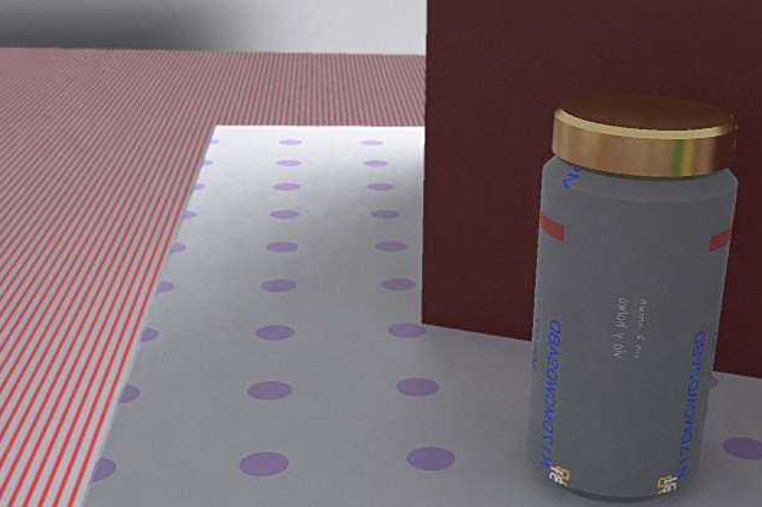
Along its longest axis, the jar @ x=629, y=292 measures 0.132 m.
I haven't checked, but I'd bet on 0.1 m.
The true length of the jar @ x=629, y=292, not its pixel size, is 0.132 m.
